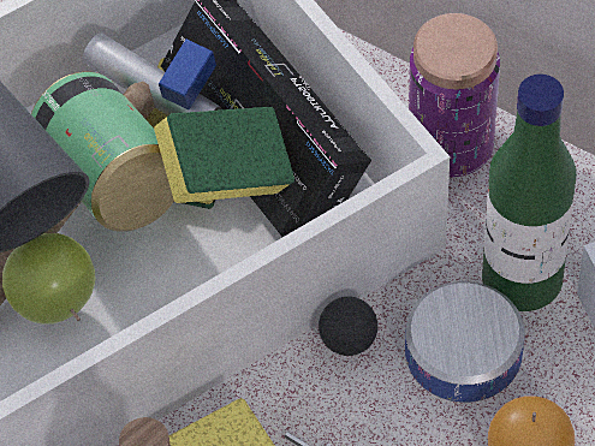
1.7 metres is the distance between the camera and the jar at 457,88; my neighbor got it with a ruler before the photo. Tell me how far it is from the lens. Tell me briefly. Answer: That's 1.7 metres.
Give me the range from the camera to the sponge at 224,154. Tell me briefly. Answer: The depth is 1.68 metres.
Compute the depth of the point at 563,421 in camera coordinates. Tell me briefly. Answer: That's 1.63 metres.
